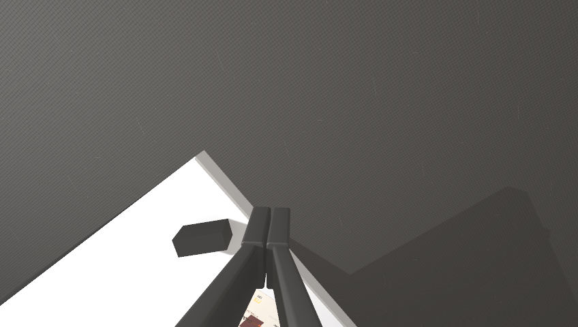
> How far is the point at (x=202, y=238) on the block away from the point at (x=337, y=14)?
0.788 meters
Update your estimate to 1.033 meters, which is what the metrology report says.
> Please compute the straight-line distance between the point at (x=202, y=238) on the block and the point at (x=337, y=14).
1.033 meters
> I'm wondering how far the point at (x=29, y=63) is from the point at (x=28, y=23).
0.16 meters
